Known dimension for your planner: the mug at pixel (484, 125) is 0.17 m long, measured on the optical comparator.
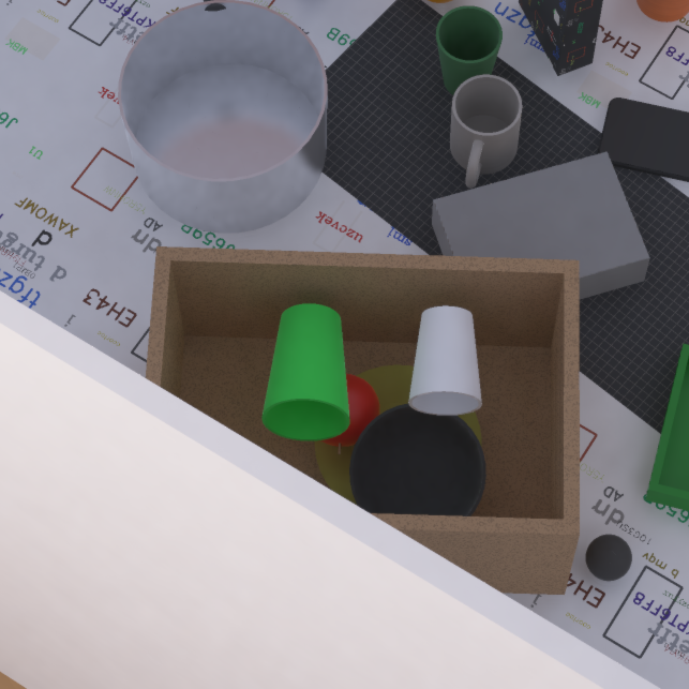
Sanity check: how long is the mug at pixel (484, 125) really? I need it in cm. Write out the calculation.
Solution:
Actual size ~ 17.0 cm (your figure)
There's nothing to calculate: the length is 17.0 cm.
